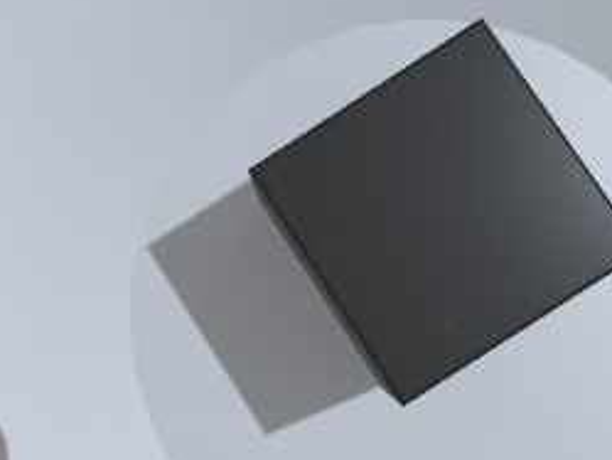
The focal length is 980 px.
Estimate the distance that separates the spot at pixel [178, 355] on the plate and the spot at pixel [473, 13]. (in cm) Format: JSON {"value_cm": 6.3}
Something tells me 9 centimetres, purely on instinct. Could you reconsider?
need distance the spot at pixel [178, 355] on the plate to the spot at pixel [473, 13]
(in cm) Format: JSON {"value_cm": 6.3}
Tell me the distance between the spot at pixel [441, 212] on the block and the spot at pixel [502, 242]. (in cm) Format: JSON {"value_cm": 0.7}
